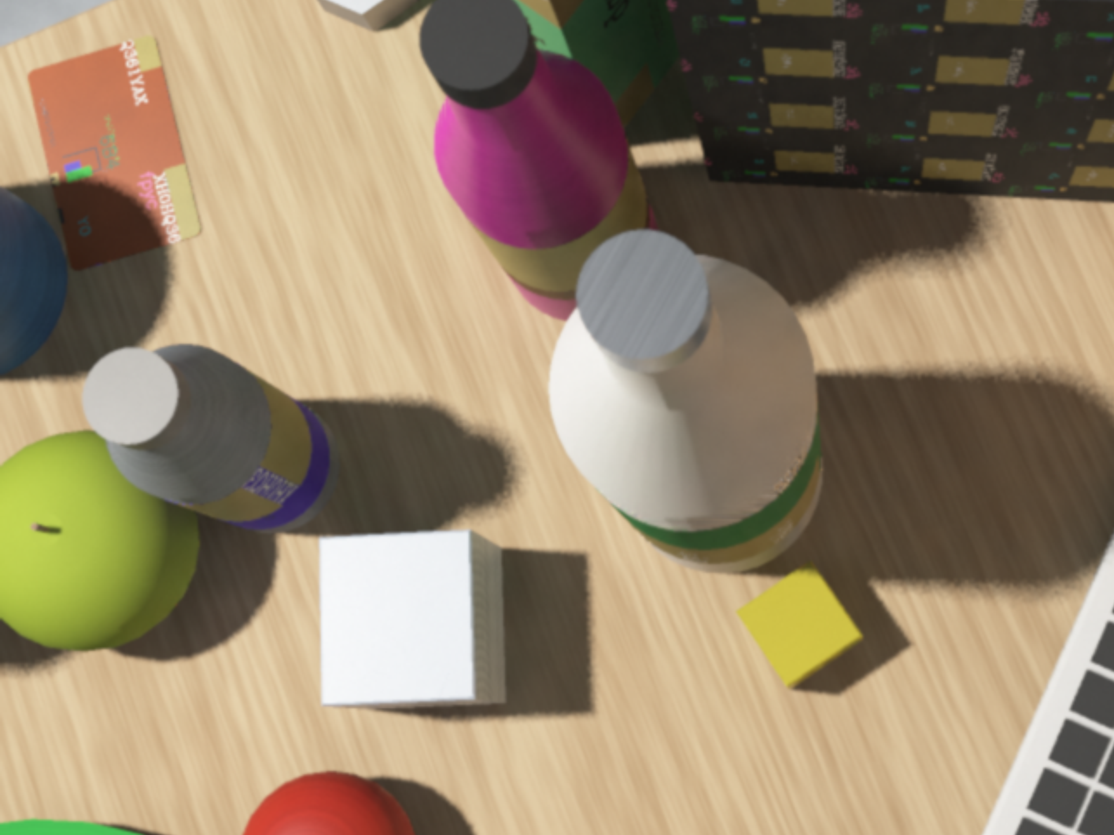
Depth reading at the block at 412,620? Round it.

Around 68 cm.

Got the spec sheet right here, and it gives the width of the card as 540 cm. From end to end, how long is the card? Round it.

Around 9 cm.

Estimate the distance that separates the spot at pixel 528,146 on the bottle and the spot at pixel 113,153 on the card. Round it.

Around 27 cm.

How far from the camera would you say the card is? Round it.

Around 79 cm.

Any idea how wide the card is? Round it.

Roughly 5 cm. The 540 cm figure must have the wrong number or unit.

